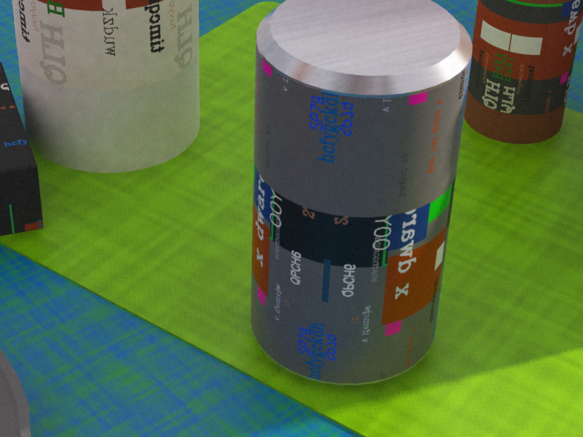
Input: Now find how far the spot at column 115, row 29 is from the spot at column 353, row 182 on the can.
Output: 0.156 metres
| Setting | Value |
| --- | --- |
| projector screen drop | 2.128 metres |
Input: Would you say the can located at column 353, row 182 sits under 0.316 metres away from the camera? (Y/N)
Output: N
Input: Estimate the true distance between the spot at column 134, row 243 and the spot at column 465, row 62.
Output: 0.172 metres
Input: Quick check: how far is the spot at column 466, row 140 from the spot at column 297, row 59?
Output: 0.207 metres
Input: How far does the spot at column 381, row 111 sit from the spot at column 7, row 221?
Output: 0.188 metres
